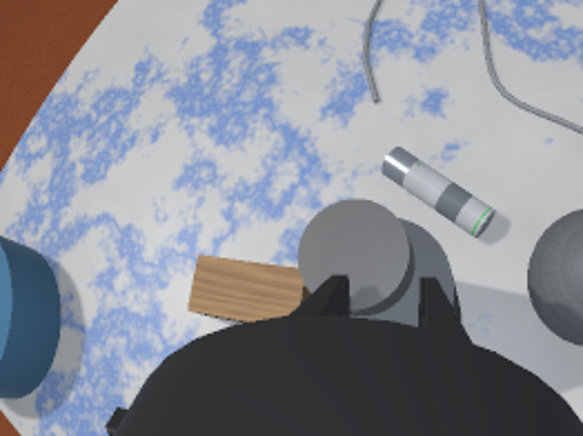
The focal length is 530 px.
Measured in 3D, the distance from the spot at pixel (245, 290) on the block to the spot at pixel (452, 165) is 13 centimetres.
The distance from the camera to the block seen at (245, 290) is 28 centimetres.
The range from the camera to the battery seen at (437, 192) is 27 centimetres.
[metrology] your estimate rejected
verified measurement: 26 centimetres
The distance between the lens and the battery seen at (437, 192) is 26 centimetres.
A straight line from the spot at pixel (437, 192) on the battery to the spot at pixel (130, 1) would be 32 centimetres long.
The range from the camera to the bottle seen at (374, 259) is 13 centimetres.
